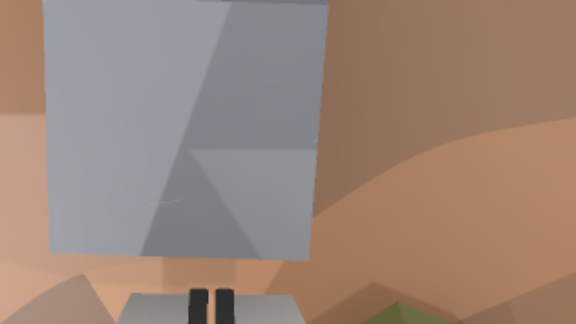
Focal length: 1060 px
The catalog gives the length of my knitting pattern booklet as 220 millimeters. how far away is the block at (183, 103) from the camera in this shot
about 99 millimeters

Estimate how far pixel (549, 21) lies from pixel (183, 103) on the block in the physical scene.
about 49 millimeters

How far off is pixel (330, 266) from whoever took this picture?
about 135 millimeters

